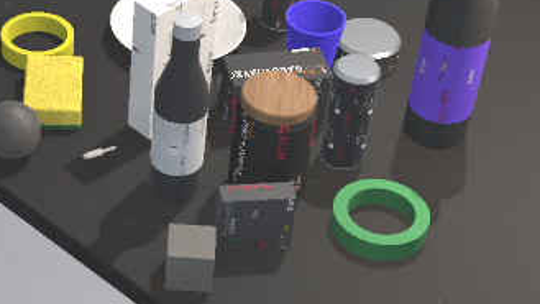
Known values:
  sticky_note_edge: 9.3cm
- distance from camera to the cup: 181cm.
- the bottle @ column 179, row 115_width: 6cm.
